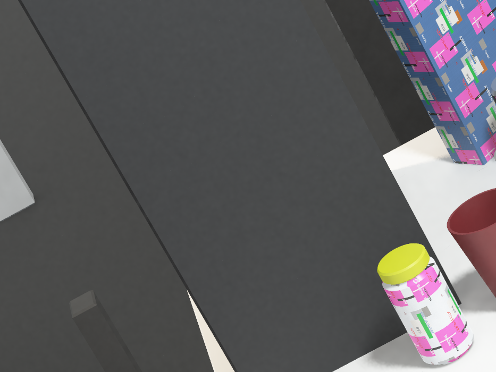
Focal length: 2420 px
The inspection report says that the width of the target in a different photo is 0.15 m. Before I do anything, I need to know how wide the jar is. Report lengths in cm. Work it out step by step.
Depth ≈ 255.8 cm
Edges: (399, 318), (450, 291)
Size in pixels = √((450 - 399)² + (318 - 291)²) = 58 px
Physical size = depth · size in pixels / focal length = 255.8 · 58 / 2420 = 6.1 cm
